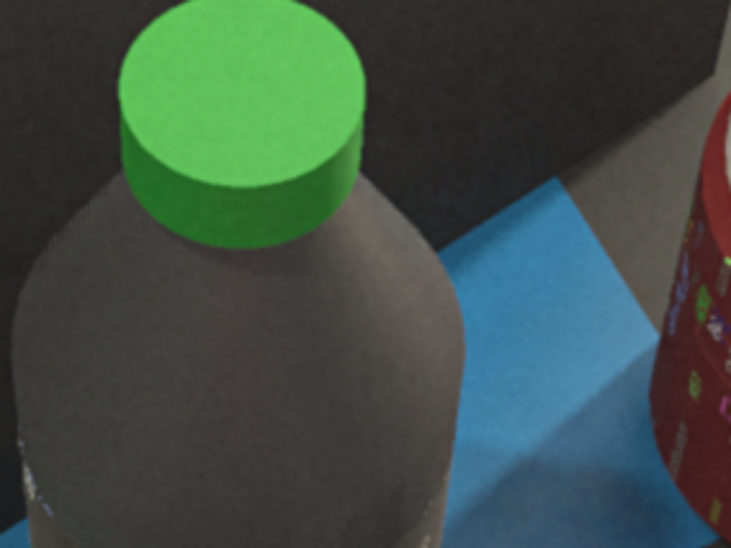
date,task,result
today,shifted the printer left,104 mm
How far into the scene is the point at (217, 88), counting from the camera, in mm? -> Roughly 359 mm
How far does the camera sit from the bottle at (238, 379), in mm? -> Roughly 376 mm
